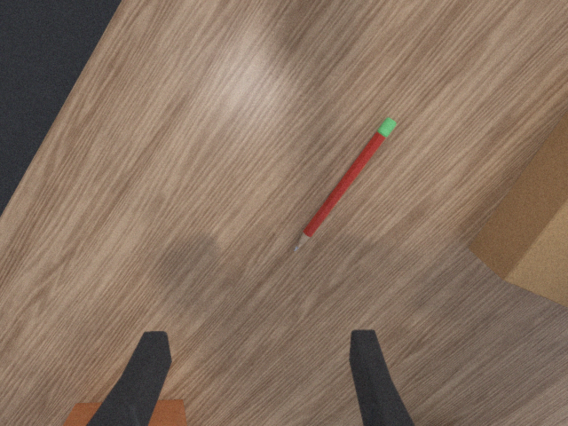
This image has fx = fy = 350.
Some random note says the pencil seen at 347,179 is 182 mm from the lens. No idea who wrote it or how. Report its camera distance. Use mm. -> Approximately 221 mm.
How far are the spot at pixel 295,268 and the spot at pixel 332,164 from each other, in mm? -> Approximately 79 mm.
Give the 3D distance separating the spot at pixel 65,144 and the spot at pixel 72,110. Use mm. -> Approximately 21 mm.
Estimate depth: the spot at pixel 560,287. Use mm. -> Approximately 214 mm.
